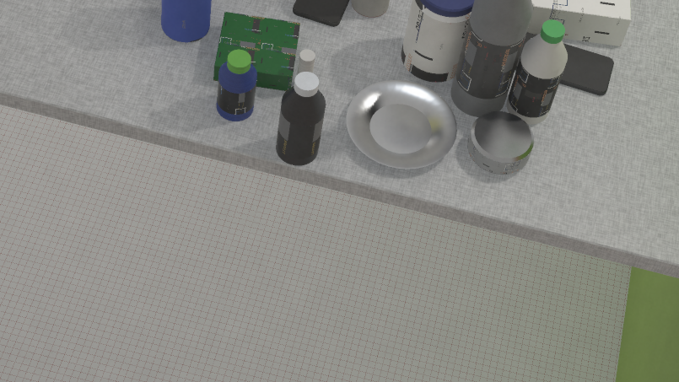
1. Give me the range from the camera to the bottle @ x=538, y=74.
~2.02 m
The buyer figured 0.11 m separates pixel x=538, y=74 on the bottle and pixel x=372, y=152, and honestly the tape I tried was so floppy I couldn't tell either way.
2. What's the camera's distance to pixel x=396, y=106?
~2.09 m
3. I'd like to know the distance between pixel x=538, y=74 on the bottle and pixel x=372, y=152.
~0.24 m
